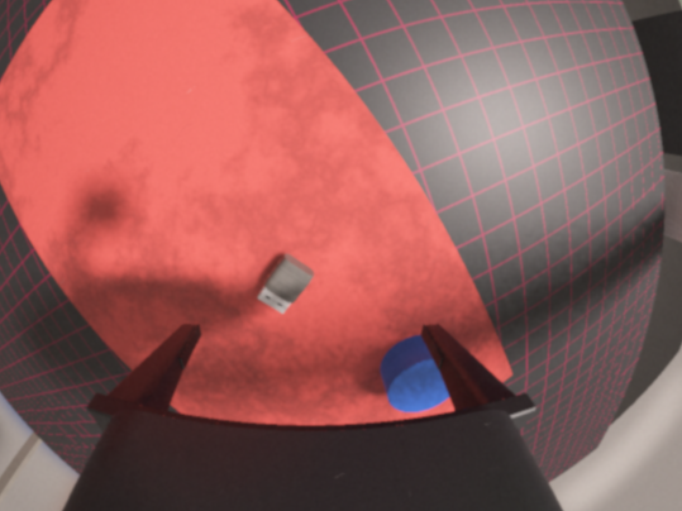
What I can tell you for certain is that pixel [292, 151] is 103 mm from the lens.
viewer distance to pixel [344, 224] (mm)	115
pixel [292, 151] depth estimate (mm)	103
